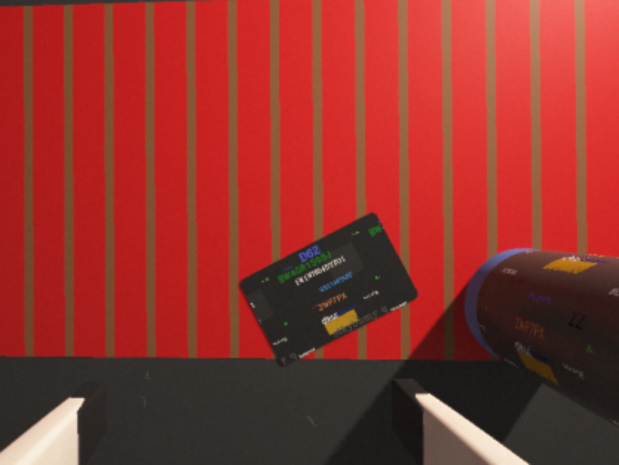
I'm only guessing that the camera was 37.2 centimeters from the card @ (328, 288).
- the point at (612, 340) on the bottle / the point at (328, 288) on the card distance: 13.5 centimeters
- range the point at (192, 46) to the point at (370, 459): 25.4 centimeters
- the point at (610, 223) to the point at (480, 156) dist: 7.9 centimeters
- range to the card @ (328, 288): 27 centimeters
